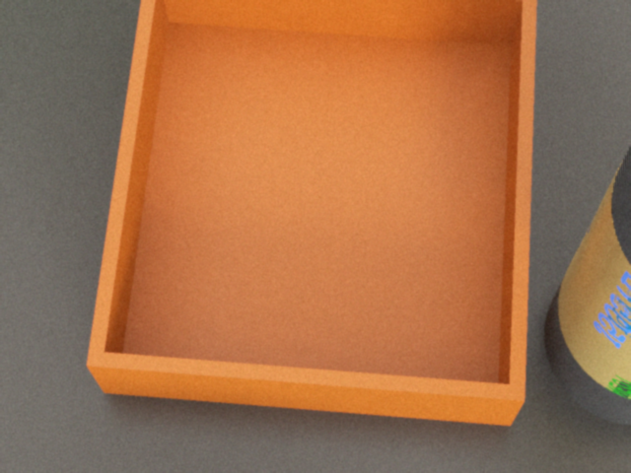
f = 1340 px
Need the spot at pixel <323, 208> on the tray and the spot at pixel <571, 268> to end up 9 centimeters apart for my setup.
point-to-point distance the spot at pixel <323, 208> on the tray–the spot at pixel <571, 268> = 13 centimeters
